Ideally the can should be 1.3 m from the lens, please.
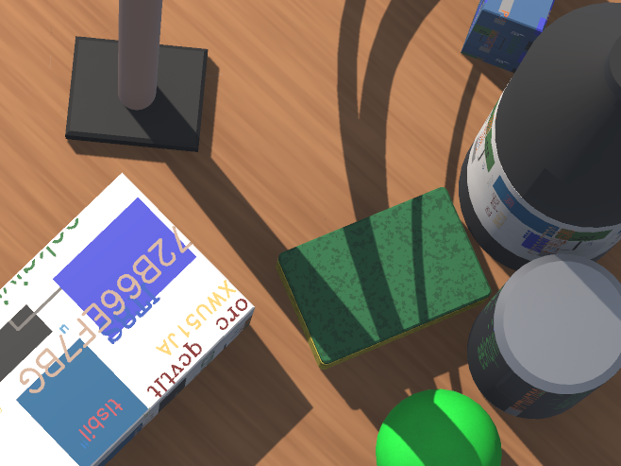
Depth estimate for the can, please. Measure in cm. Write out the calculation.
Physical span ~ 6.3 cm
Edges: (501, 288), (598, 386)
Span in the image = sqrt((598 - 501)**2 + (386 - 288)**2) = 138 px
Focal length ~ 3150 px
Distance from the camera = focal length * physical span / span in the image = 3150 * 6.3 / 138 = 143.8 cm
